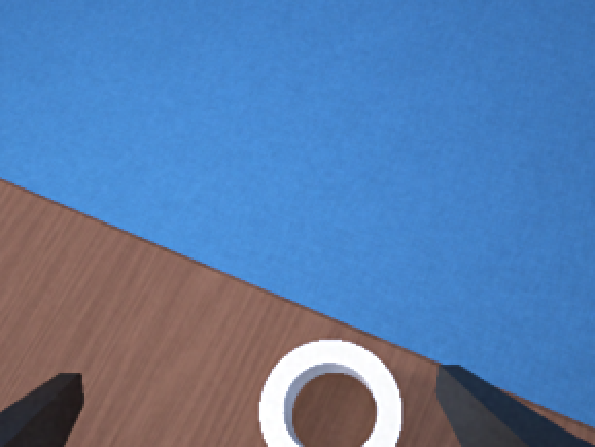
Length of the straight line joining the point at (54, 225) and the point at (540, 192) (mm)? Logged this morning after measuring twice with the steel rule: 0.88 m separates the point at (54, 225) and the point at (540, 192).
880 mm
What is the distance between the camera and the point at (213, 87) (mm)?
approx. 1137 mm
